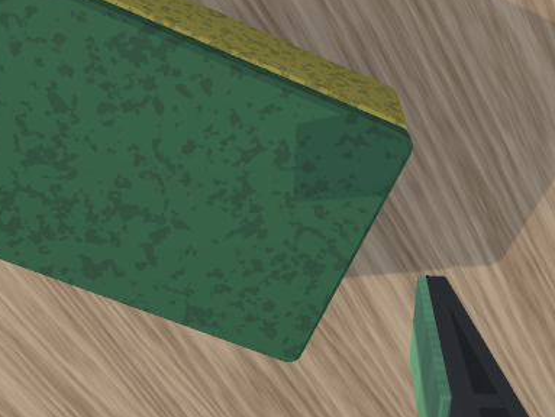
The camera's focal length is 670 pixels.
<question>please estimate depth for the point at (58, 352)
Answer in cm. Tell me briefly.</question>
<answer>The depth is 20.5 centimeters.</answer>
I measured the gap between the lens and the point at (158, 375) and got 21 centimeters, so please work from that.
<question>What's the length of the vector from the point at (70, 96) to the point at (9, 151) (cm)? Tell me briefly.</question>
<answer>It comes to 1.8 centimeters.</answer>
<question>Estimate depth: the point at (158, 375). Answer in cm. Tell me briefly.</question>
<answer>According to the information above, 21 centimeters.</answer>
